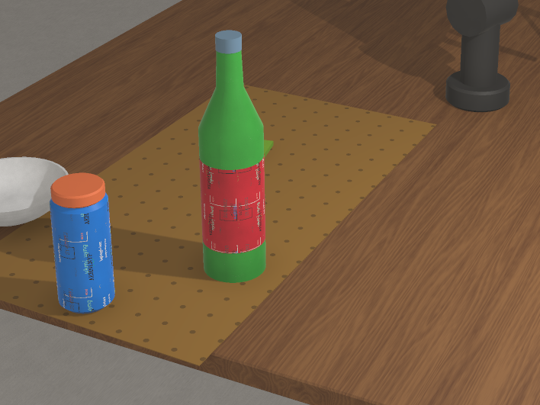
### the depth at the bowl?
roughly 161 centimeters

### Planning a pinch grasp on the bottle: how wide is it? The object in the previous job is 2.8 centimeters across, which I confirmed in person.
roughly 7 centimeters

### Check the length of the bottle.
roughly 31 centimeters

